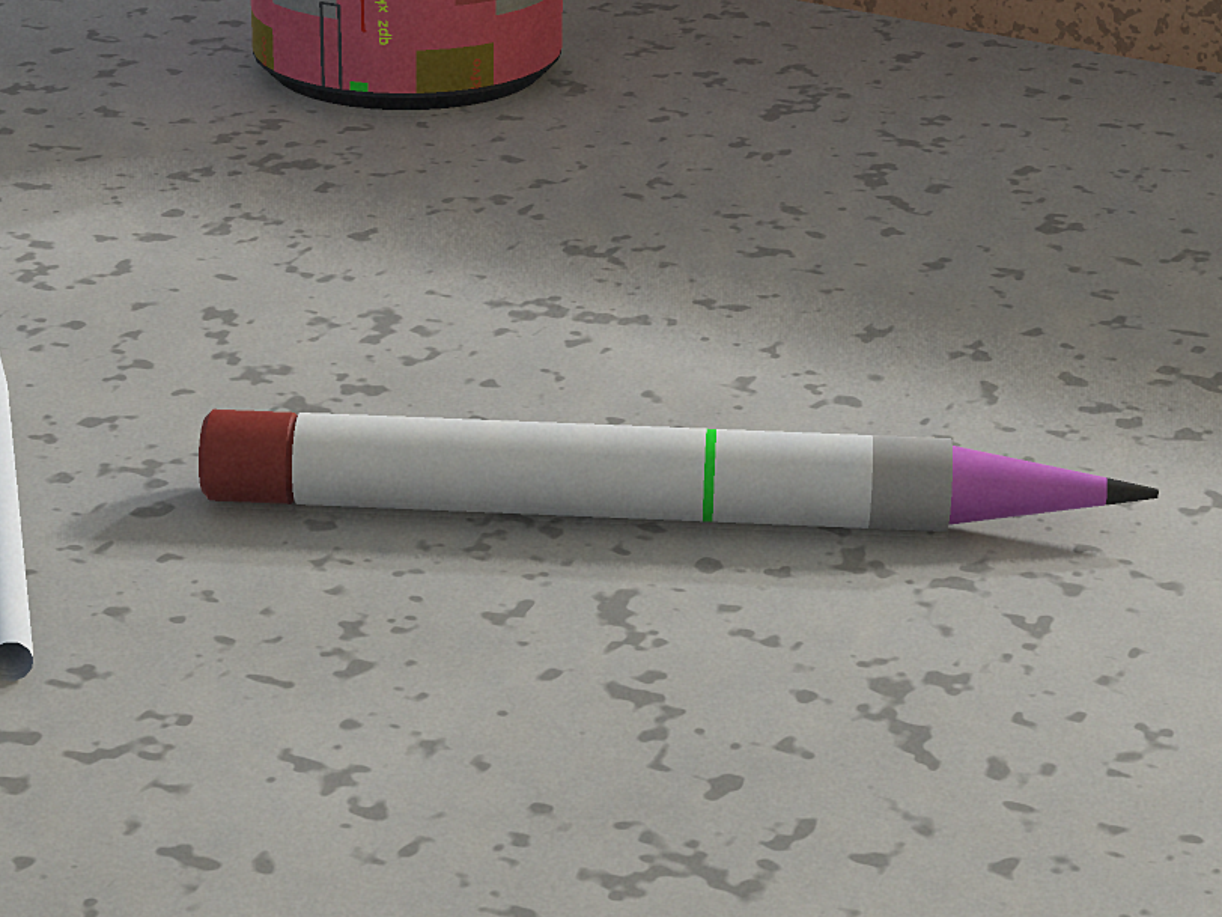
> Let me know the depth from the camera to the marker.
Around 43.3 cm.
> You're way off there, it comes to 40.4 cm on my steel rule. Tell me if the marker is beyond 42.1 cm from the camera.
No.
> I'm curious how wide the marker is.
Around 1.3 cm.
